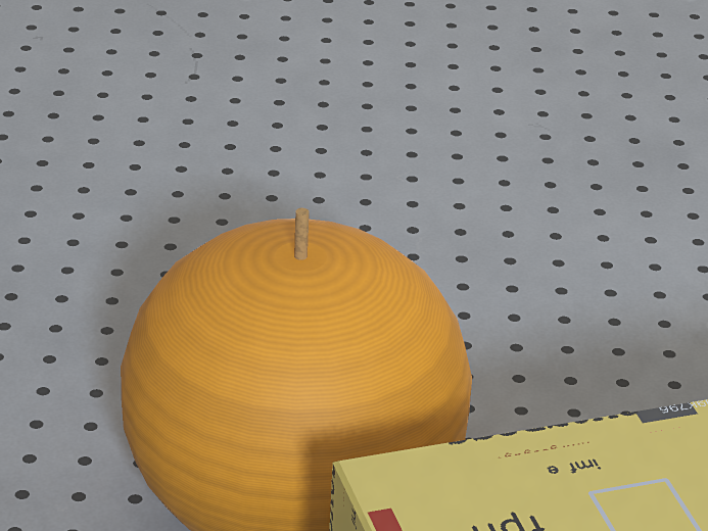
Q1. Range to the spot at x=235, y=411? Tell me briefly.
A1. Around 425 mm.

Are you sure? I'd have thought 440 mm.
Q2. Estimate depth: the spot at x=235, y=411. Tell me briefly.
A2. Somewhere near 425 mm.

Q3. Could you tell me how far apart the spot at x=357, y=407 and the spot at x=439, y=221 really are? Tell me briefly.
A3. About 148 mm apart.

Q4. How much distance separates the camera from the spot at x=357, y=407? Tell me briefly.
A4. Maybe 426 mm.

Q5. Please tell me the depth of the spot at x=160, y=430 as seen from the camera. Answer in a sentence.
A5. The depth is 435 mm.

